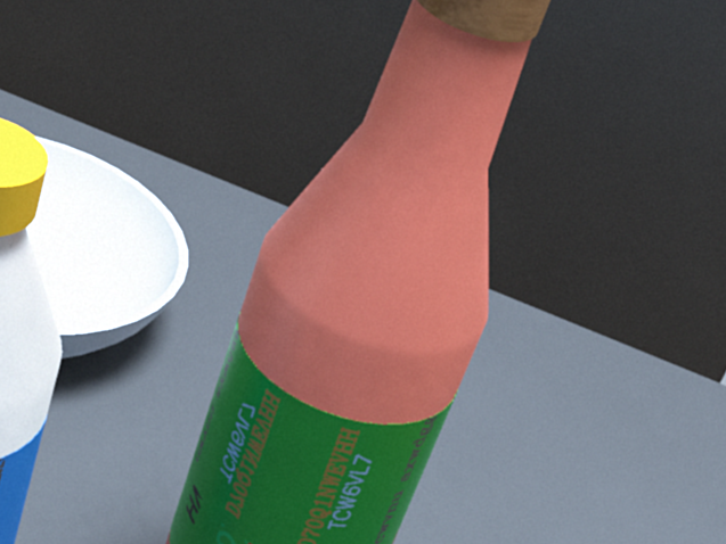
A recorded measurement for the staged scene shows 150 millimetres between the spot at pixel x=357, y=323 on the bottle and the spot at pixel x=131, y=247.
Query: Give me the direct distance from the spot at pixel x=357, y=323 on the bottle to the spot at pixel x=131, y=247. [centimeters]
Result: 15cm
